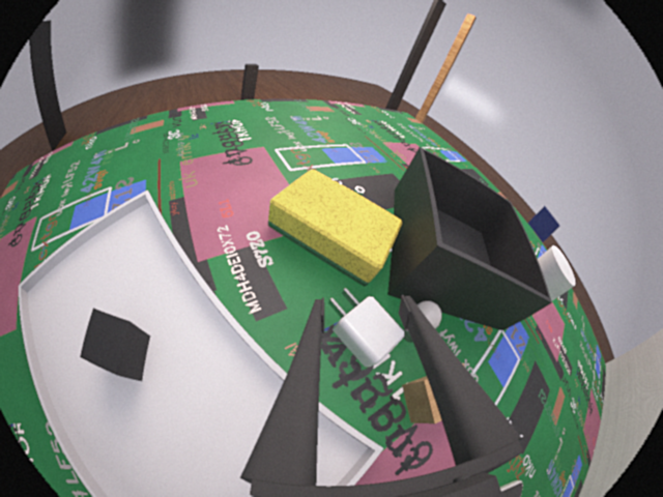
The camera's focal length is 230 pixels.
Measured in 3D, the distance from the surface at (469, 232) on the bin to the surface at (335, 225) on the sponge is 20.7 centimeters.
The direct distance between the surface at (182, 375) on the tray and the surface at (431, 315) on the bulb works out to 16.6 centimeters.
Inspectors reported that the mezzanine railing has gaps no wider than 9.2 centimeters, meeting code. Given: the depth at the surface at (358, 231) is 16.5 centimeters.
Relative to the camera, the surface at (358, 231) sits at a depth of 16.5 centimeters.
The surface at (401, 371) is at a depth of 13.9 centimeters.
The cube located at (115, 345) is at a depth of 6.9 centimeters.
